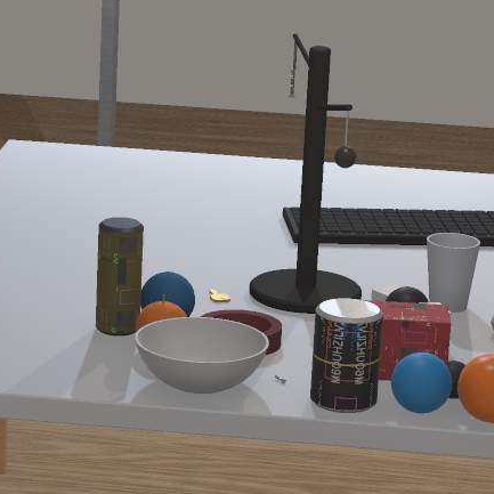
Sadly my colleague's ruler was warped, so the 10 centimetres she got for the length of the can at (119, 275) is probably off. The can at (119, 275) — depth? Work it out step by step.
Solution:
Physical size ≈ 14.1 cm
Opposite edges: (117, 336), (121, 217)
Size in pixels = sqrt((121 - 117)^2 + (336 - 217)^2) = 119 px
Focal length ≈ 2130 px
Depth = focal length * physical size / size in pixels = 2130 * 14.1 / 119 = 252.4 cm
